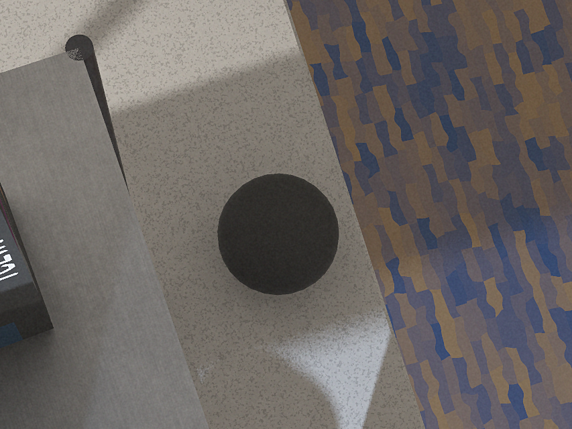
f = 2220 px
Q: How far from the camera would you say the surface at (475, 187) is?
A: 85.5 in
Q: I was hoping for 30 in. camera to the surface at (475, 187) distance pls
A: 85.5 in
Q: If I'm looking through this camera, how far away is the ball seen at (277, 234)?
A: 46.6 in
